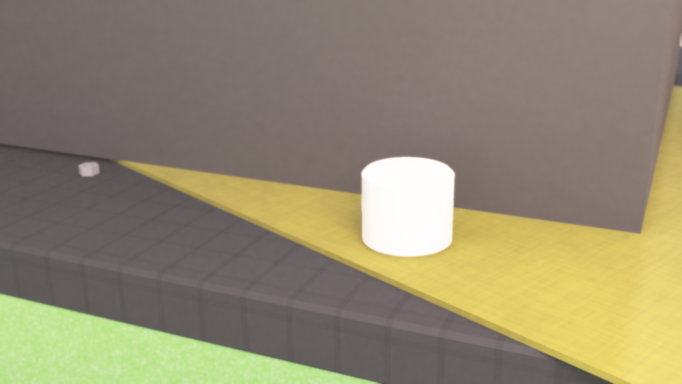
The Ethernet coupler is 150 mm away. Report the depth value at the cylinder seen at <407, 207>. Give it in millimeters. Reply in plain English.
The depth is 299 mm.
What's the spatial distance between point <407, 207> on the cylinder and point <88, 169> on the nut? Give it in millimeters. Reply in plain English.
Approximately 206 mm.
